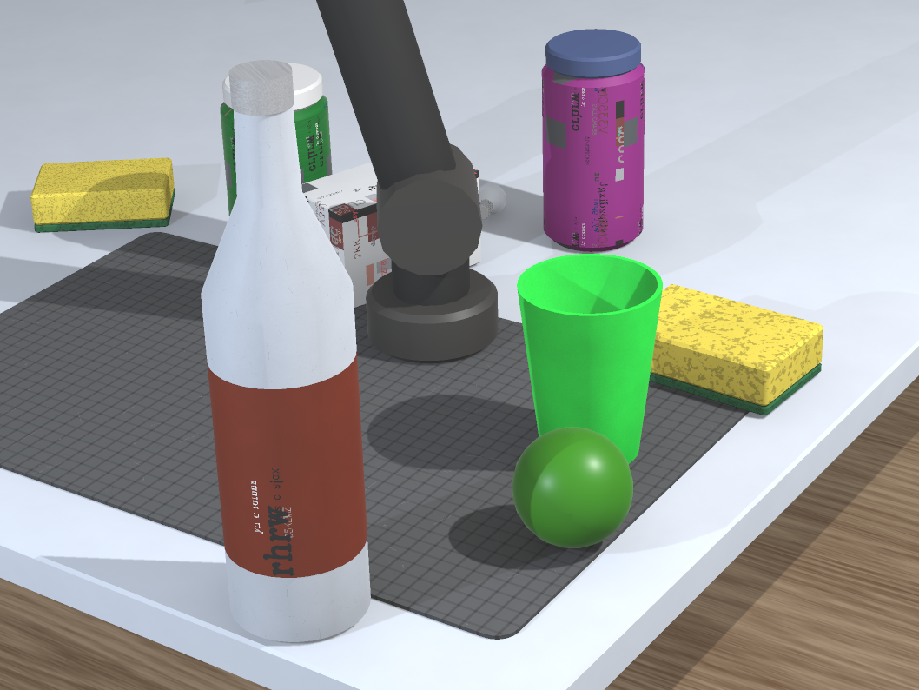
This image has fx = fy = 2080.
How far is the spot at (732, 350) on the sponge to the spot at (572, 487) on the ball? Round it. about 22 cm
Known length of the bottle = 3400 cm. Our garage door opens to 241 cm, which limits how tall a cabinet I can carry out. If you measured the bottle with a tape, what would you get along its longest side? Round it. That 3400 cm doesn't fit this picture. I'd estimate 31 cm.
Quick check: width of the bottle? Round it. about 7 cm
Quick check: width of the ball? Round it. about 7 cm
